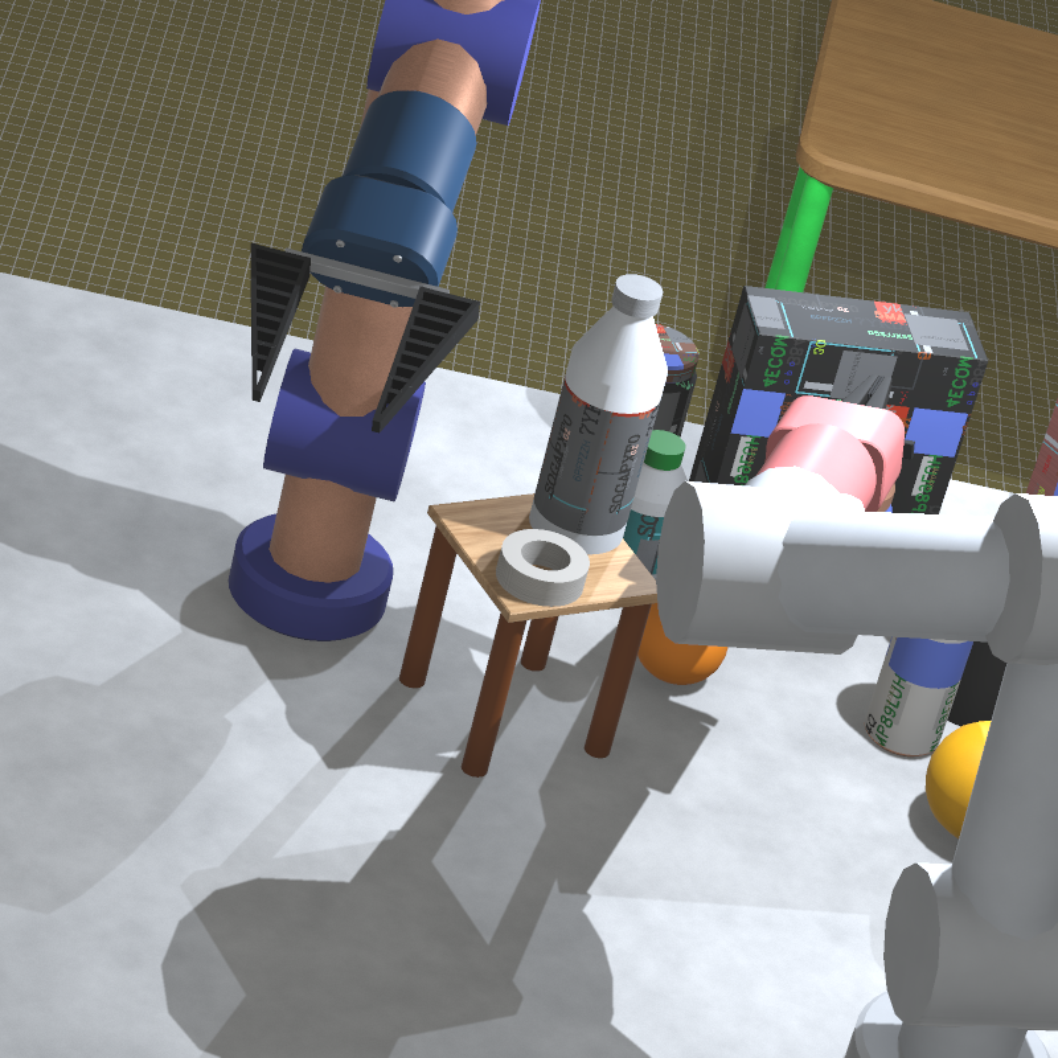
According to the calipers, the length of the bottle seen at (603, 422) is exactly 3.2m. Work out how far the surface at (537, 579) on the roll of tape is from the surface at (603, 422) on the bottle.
0.11m
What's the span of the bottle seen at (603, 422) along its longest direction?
3.2m can't be right. It looks like about 0.18m.
